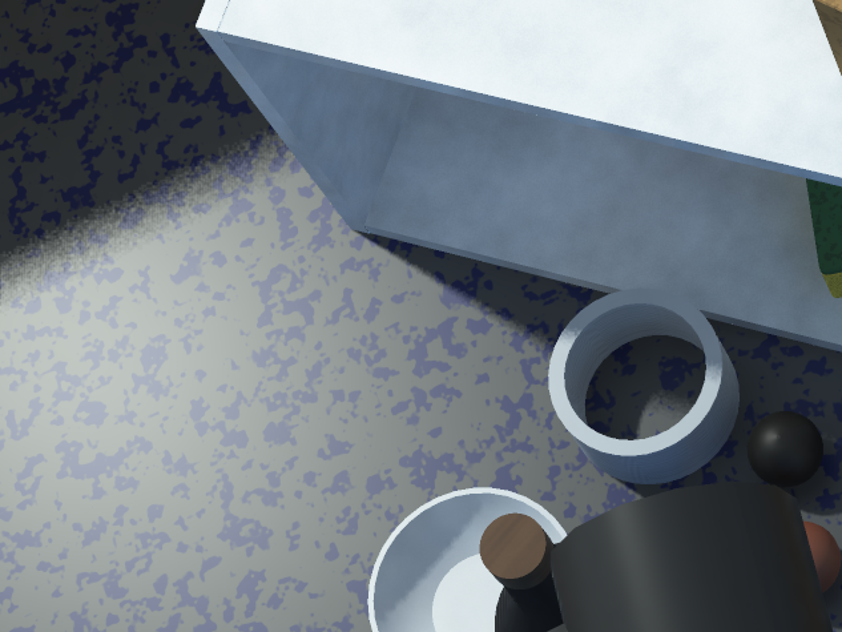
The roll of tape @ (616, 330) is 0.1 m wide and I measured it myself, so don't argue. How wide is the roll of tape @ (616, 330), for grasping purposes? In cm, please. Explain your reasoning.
Actual size ≈ 10.0 cm (given)
No estimate is needed, so the answer is 10.0 cm.
